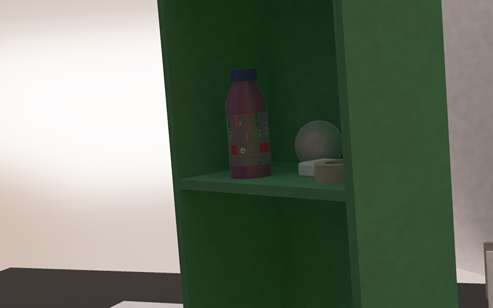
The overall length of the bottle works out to 123 mm.
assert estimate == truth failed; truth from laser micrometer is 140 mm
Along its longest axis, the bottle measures 140 mm.
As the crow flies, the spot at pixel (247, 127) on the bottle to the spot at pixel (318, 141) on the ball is 95 mm.
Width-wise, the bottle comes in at 53 mm.
